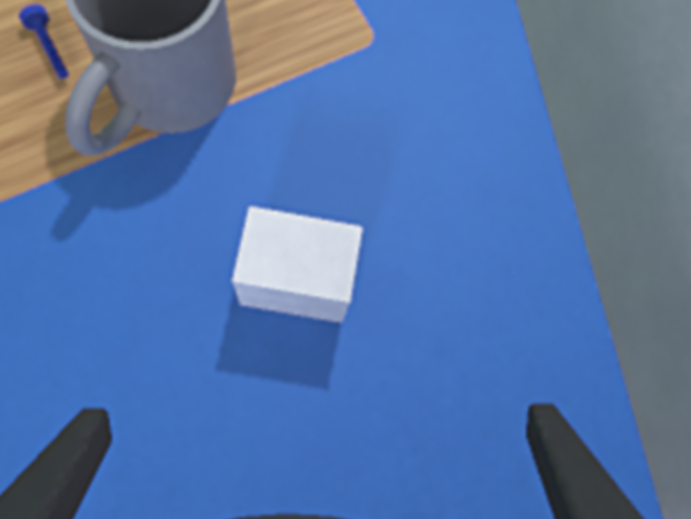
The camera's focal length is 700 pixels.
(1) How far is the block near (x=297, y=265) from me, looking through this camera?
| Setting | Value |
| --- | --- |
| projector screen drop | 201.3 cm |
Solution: Around 30 cm.
